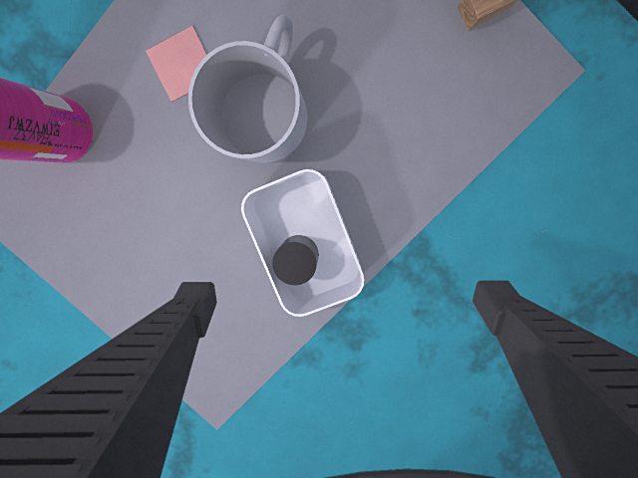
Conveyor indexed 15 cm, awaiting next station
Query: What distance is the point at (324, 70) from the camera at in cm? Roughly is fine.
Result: 37 cm
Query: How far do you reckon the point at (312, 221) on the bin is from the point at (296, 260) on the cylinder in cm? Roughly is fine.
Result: 6 cm
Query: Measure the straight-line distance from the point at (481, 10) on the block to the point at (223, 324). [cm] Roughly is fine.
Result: 39 cm
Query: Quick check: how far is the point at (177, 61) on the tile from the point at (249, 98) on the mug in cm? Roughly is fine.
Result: 8 cm
